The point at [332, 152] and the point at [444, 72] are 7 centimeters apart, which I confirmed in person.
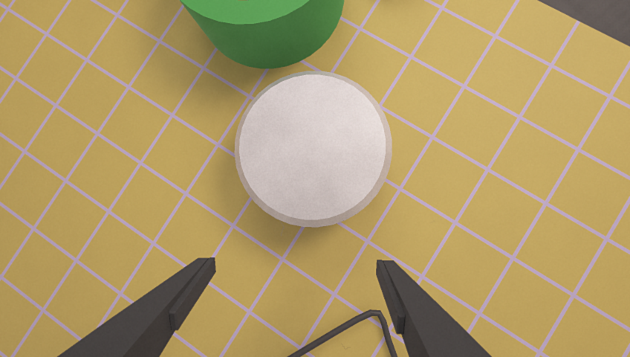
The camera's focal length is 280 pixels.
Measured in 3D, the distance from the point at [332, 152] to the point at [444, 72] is 7 centimeters.
